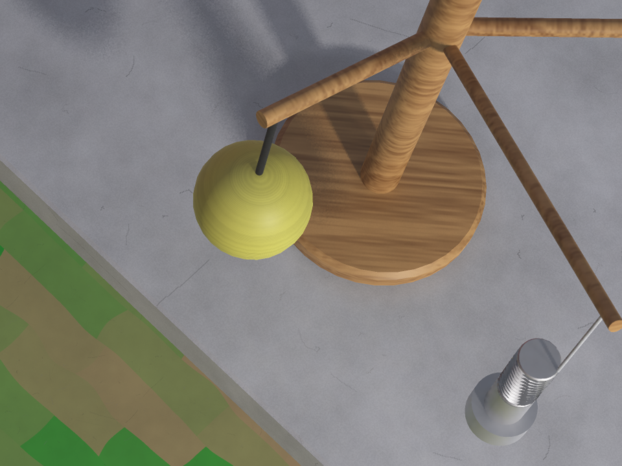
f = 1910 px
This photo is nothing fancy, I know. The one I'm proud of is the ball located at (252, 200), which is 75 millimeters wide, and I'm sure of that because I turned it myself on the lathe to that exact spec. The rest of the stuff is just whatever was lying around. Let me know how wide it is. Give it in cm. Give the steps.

Physical size ≈ 7.5 cm, as given
There's nothing to calculate: the width is 7.5 cm.
